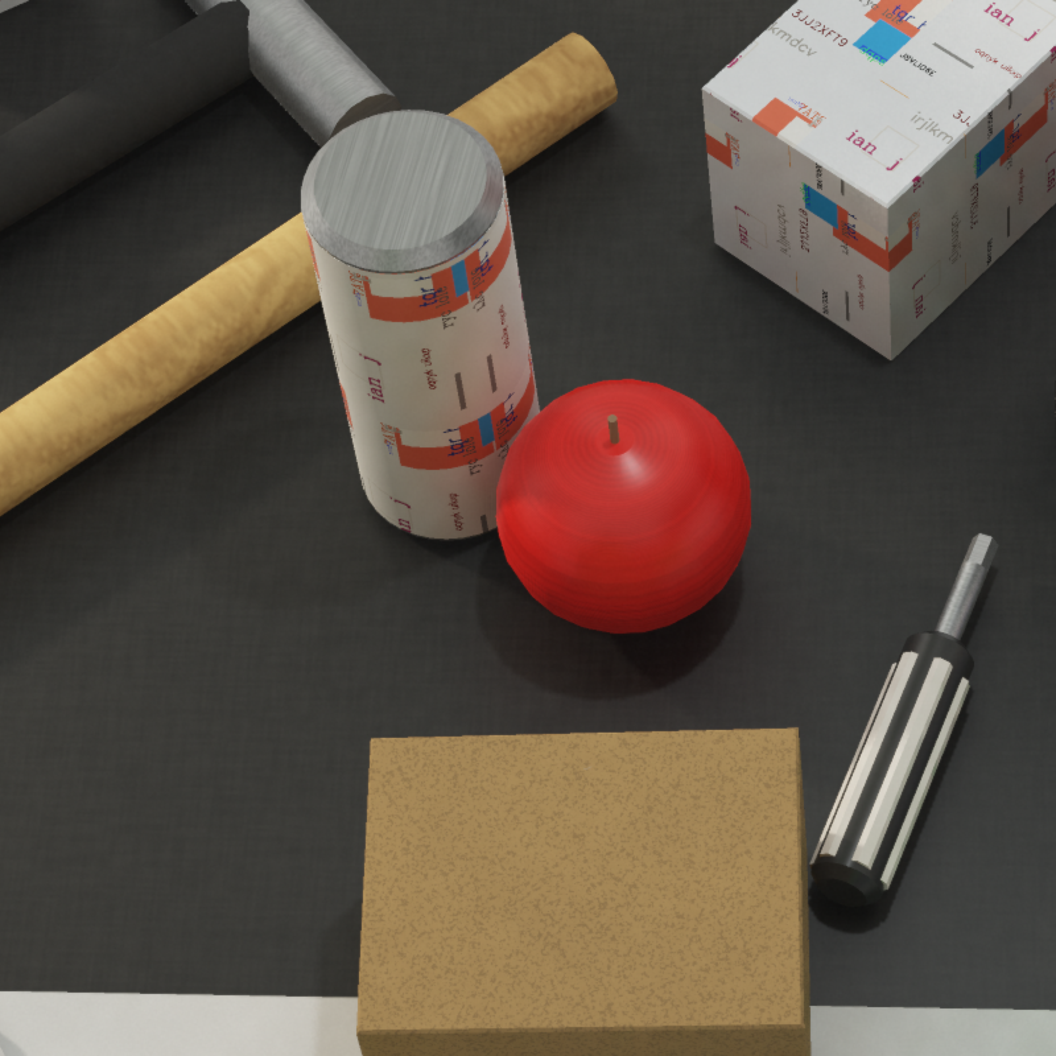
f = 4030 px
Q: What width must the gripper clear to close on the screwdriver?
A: ~2 centimeters
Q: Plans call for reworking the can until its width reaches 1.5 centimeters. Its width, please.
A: ~5.2 centimeters
